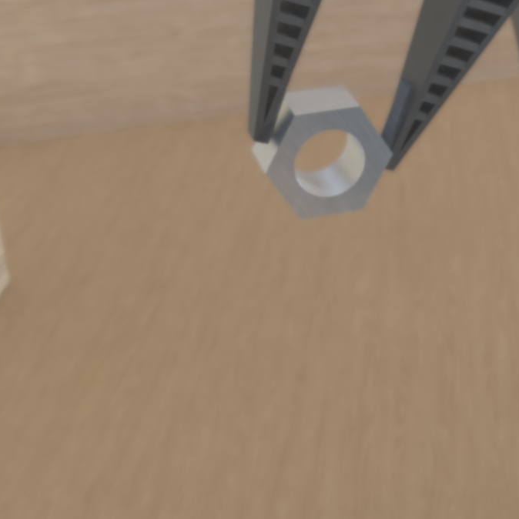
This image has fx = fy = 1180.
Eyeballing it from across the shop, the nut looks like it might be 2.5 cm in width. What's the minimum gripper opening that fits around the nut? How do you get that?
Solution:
Depth ~ 32.5 cm
Opposite edges: (276, 187), (367, 117)
Span in pixels = sqrt((367 - 276)**2 + (187 - 117)**2) = 115 px
True span = depth * span in pixels / focal length = 32.5 * 115 / 1180 = 3.2 cm
